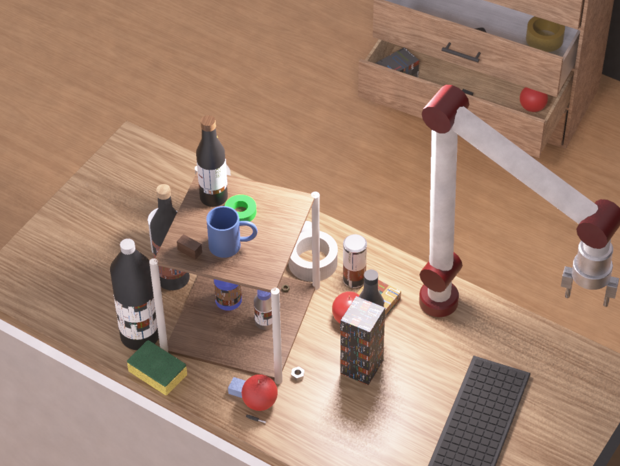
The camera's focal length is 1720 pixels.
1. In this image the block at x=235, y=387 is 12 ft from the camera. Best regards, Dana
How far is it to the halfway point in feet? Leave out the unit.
6
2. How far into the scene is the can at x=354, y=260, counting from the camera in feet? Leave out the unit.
12.4
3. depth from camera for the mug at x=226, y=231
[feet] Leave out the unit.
11.3
